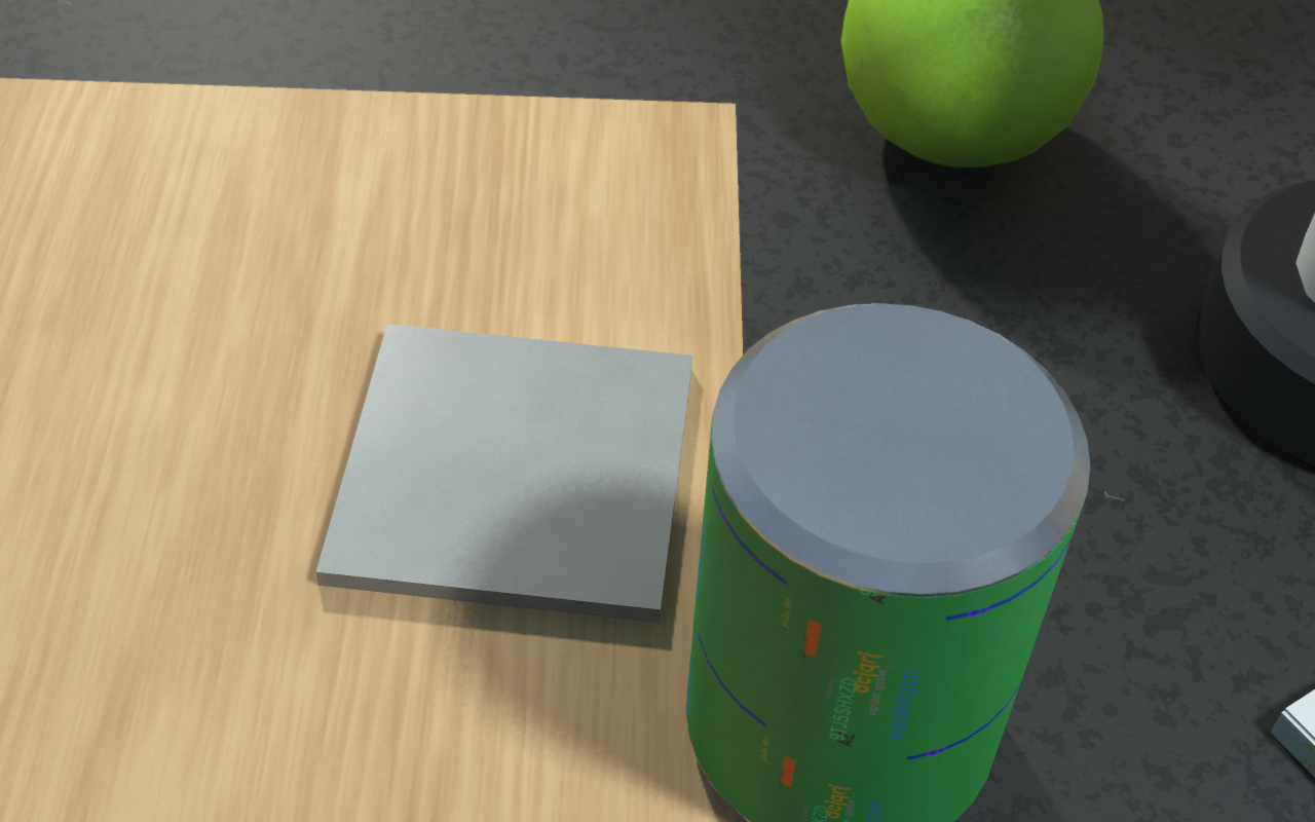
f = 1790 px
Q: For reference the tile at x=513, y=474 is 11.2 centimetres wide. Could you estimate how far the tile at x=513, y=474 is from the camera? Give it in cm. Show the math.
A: True size = 11.2 cm (from the question)
Edge pixels: (351, 453), (676, 489)
Size in pixels = √((676 - 351)² + (489 - 453)²) = 327 px
Depth = focal length × true size / size in pixels = 1790 × 11.2 / 327 = 61.3 cm
